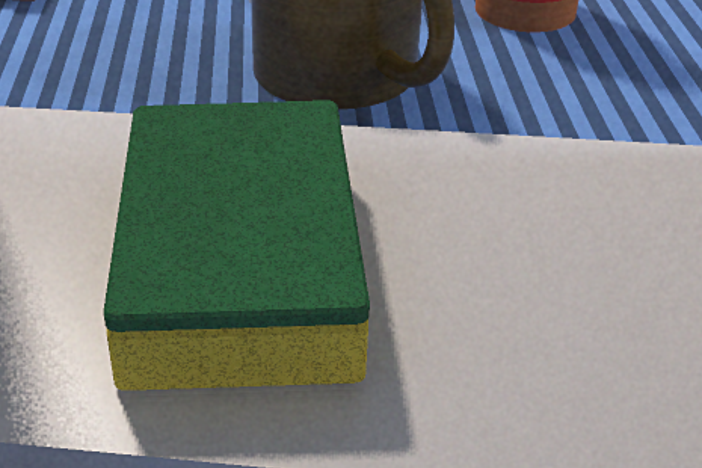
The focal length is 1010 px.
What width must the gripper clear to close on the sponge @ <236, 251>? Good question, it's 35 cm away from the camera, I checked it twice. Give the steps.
Distance ≈ 35.0 cm (your figure)
Edges: (113, 248), (357, 240)
Span in pixels = √((357 − 113)² + (248 − 240)²) = 244 px
True span = distance × span in pixels / focal length = 35.0 × 244 / 1010 = 8.5 cm
